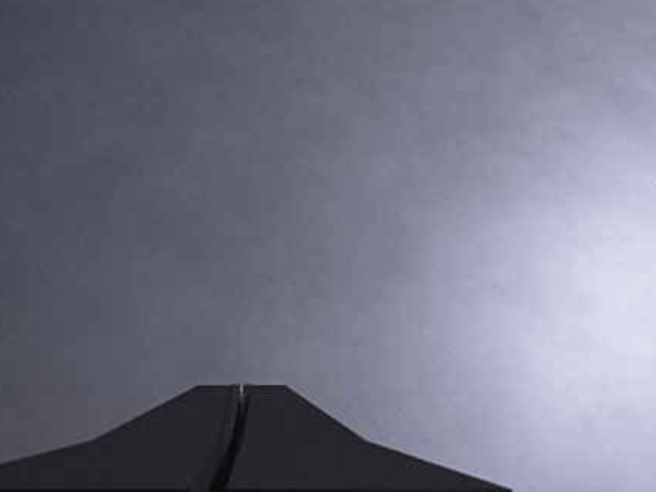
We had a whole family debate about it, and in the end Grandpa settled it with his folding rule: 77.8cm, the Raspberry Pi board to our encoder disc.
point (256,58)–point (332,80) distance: 6.6cm
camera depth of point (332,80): 51.1cm
